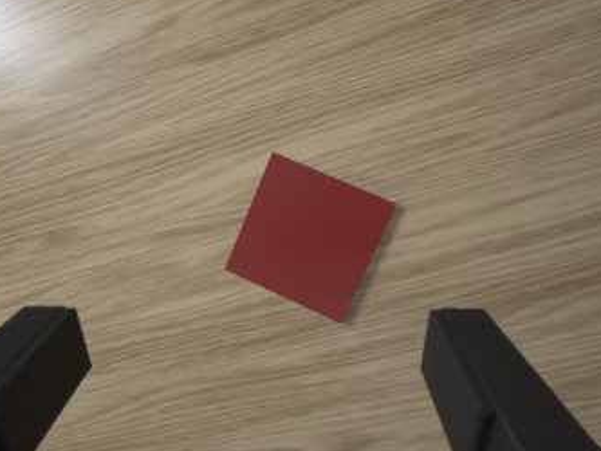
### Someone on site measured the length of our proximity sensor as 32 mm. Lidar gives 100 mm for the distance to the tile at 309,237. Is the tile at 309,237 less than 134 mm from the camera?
yes

